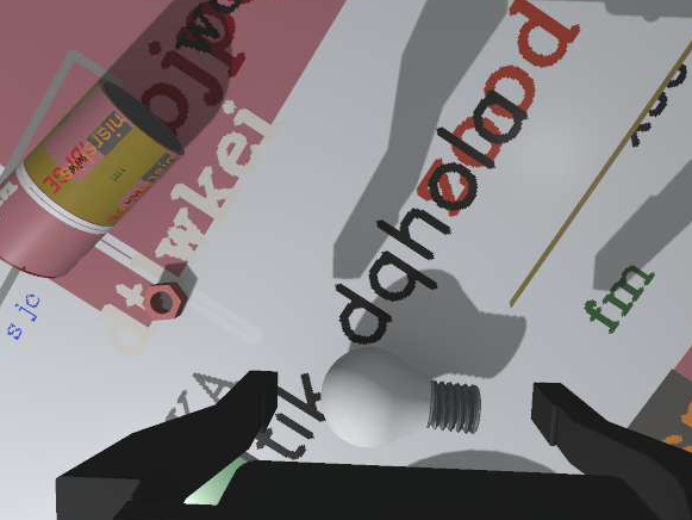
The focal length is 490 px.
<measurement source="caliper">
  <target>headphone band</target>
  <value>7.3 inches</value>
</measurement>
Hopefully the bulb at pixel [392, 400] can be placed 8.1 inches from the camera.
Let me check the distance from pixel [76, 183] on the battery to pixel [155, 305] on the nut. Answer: ~2.1 inches
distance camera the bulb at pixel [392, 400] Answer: Looks like 6.2 inches.
